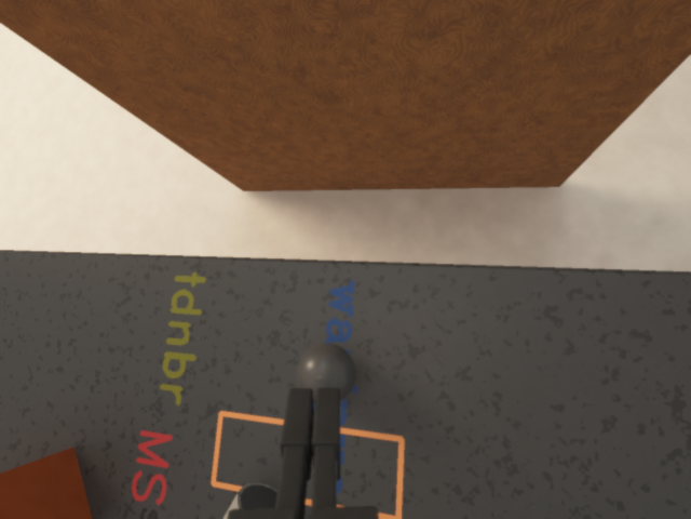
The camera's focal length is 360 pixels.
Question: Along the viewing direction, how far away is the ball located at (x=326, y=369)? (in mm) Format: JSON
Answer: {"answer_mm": 169}

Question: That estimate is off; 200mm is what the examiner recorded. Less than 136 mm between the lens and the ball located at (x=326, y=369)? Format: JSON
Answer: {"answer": false}

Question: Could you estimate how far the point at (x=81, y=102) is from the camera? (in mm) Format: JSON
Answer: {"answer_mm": 1720}

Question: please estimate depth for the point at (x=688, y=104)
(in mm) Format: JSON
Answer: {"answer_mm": 1142}

